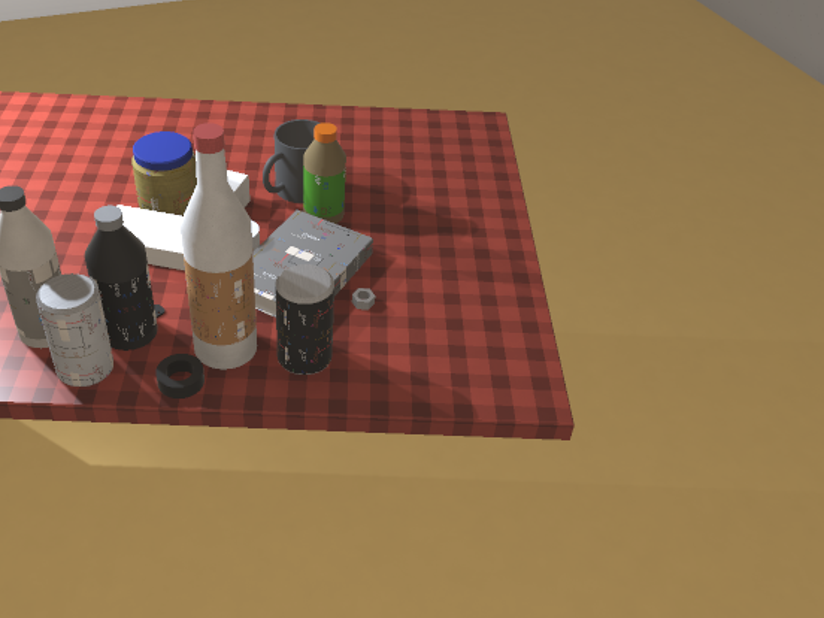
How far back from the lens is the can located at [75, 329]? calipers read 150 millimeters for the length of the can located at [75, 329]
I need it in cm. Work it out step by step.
Physical size ≈ 15.0 cm (your figure)
Edges: (62, 274), (90, 384)
Size in the image = √((90 − 62)² + (384 − 274)²) = 114 px
Focal length ≈ 880 px
Distance from the camera = focal length × physical size ÷ size in the image = 880 × 15.0 ÷ 114 = 115.8 cm
